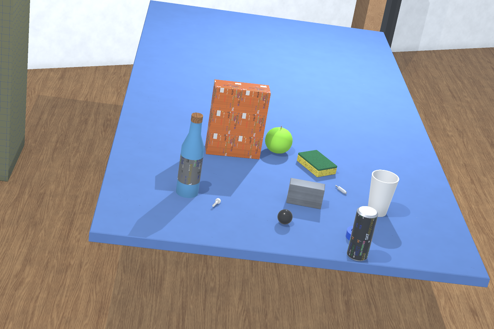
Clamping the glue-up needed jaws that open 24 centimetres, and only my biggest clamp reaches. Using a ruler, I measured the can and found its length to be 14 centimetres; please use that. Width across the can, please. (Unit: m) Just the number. 0.05
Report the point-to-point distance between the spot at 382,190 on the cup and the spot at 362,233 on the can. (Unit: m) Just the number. 0.24
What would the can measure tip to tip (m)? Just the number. 0.14
